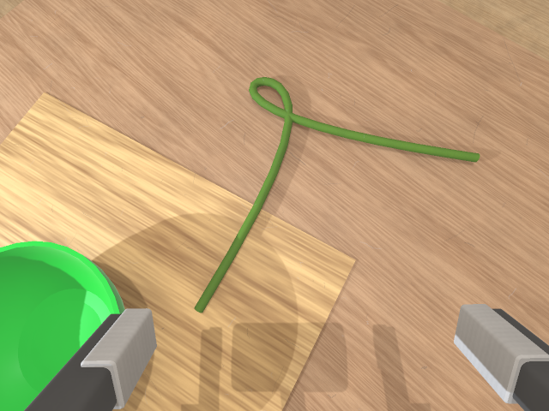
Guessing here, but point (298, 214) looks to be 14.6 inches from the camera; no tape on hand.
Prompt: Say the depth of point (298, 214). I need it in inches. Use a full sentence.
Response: Point (298, 214) sits 8.1 inches from the camera.

